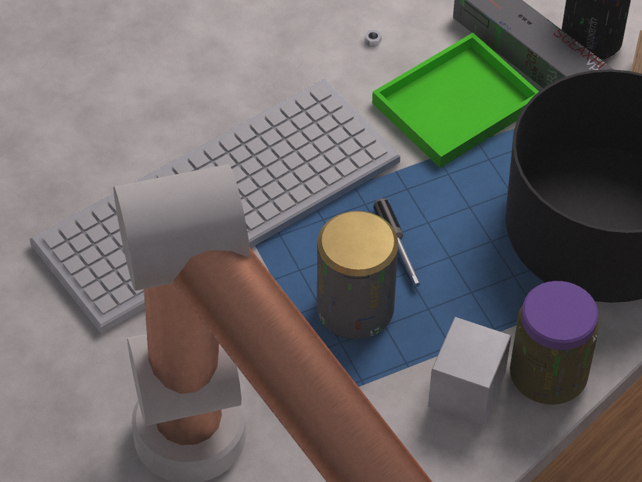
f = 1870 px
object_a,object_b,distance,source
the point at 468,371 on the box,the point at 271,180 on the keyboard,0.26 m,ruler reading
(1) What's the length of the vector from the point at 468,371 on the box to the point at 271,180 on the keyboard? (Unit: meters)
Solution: 0.26 m
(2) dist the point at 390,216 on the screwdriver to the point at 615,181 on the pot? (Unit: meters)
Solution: Approximately 0.19 m
